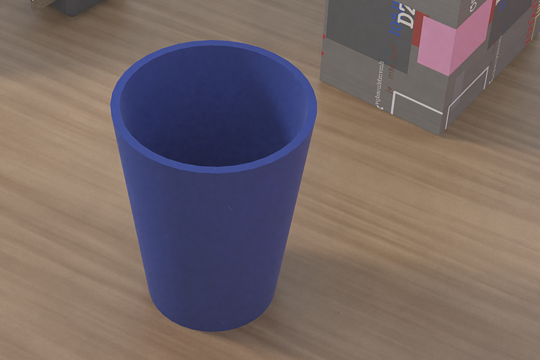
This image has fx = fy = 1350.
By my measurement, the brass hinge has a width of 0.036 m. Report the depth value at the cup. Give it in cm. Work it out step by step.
True size ≈ 6.1 cm
Endpoints: (130, 202), (304, 165)
Size in pixels = √((304 − 130)² + (202 − 165)²) = 178 px
Depth = focal length × true size ÷ size in pixels = 1350 × 6.1 ÷ 178 = 46.3 cm
